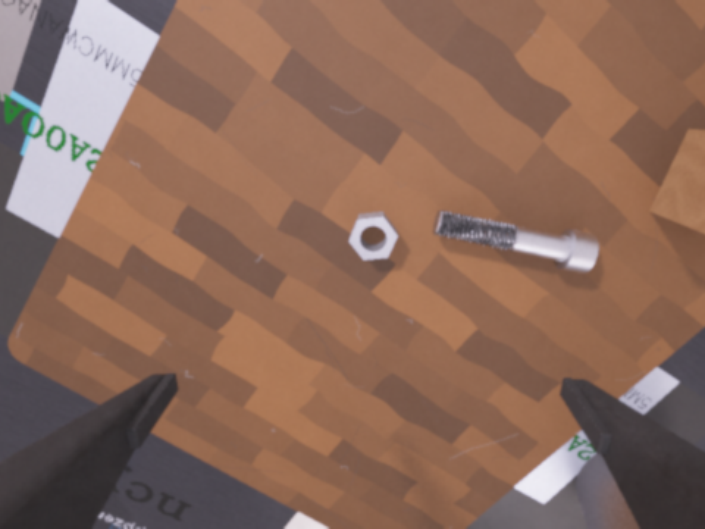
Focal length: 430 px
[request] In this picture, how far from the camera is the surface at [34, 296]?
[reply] 22.5 cm.
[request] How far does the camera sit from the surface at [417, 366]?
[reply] About 22.7 cm.
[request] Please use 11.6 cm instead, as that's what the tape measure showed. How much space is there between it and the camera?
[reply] The stated value is 11.6 cm.
